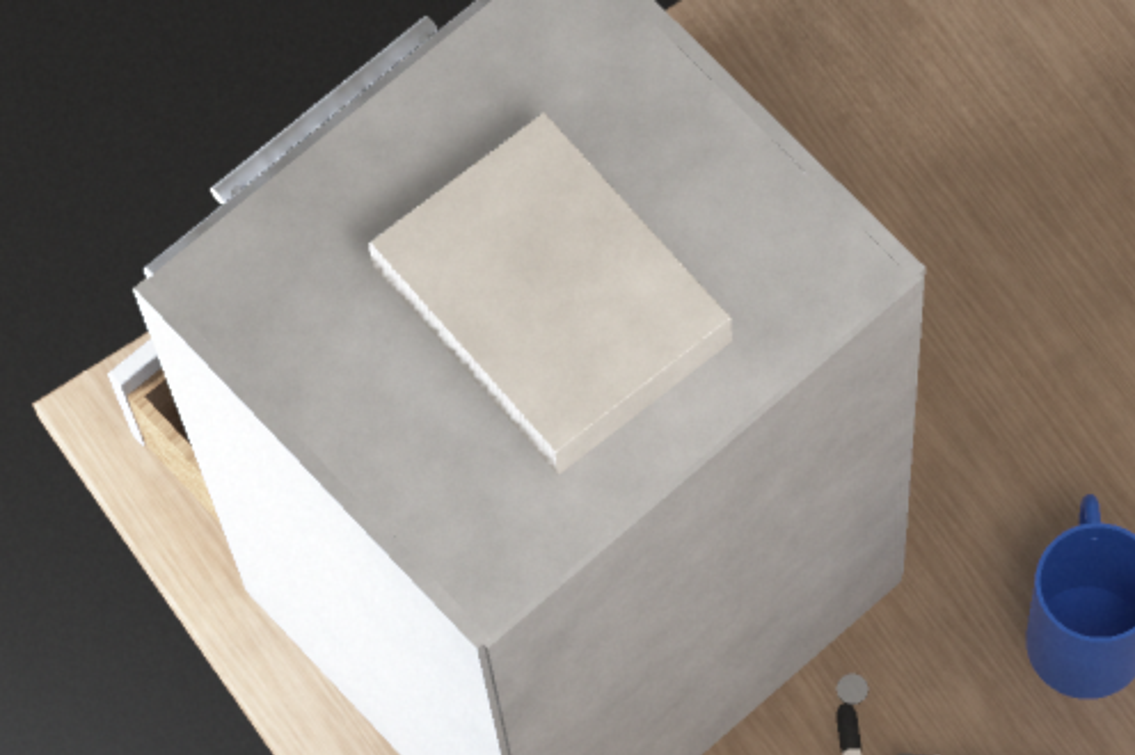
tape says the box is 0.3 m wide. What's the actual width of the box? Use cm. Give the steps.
Real span ≈ 30.0 cm (from the question)
There's nothing to calculate: the width is 30.0 cm.
